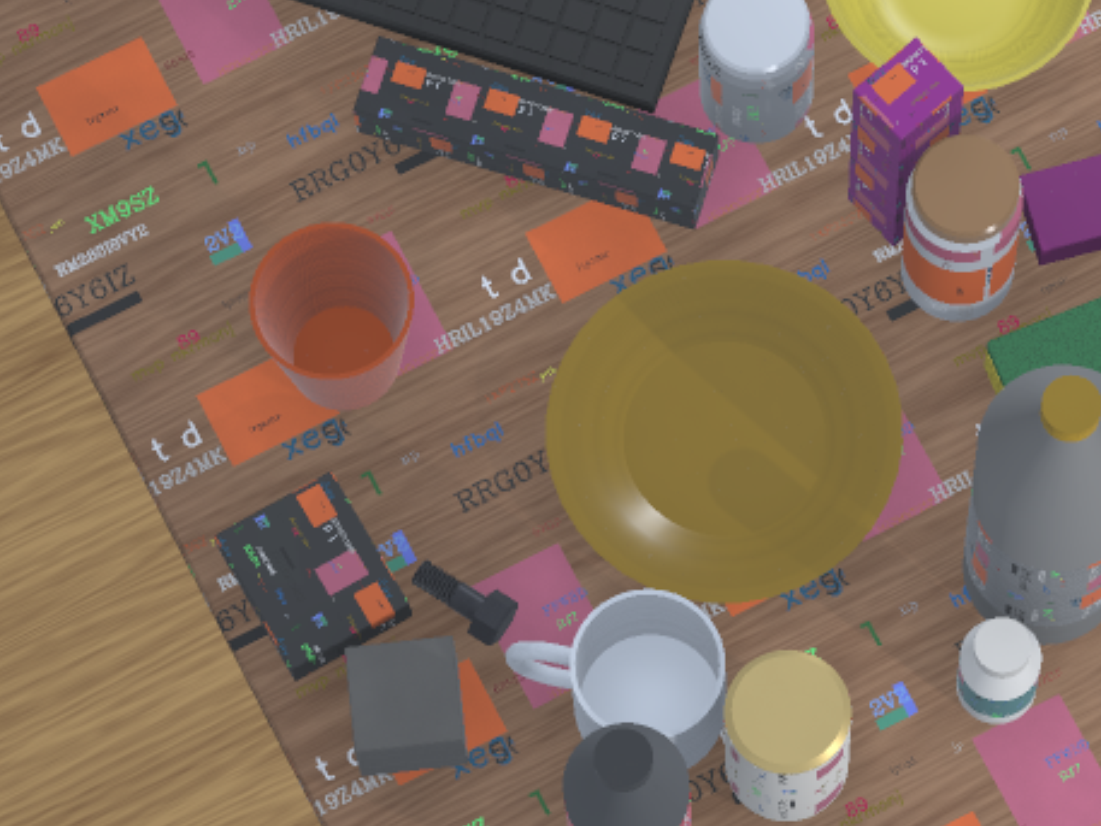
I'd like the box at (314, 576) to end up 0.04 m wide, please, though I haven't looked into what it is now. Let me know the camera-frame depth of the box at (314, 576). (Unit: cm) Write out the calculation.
Physical size ≈ 7.3 cm
Edges: (253, 610), (372, 541)
Size in the image = √((372 - 253)² + (610 - 541)²) = 138 px
Focal length ≈ 6020 px
Distance from the camera = focal length · physical size / size in the image = 6020 · 7.3 / 138 = 318.4 cm
